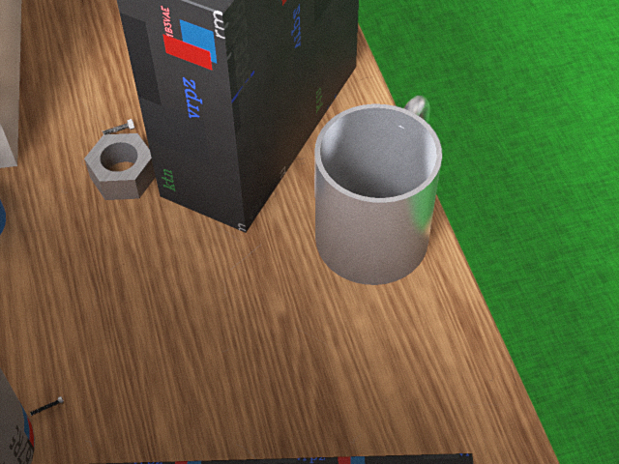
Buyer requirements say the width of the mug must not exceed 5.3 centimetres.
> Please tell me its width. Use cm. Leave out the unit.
6.8
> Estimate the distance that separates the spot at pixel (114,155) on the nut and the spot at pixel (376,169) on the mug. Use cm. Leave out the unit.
17.4
